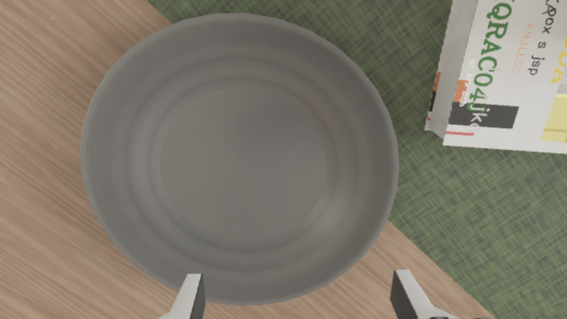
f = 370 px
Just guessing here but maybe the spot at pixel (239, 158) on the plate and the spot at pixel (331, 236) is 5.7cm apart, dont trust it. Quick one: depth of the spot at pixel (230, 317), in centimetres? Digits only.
27.8
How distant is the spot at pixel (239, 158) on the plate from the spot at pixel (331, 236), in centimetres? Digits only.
7.7
